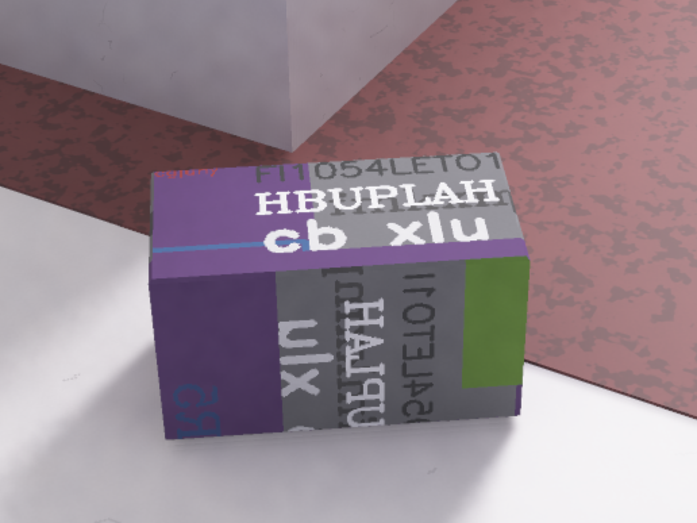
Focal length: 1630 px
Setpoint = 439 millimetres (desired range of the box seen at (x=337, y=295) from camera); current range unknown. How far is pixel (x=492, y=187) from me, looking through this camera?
361 millimetres

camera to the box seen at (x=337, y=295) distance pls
342 millimetres

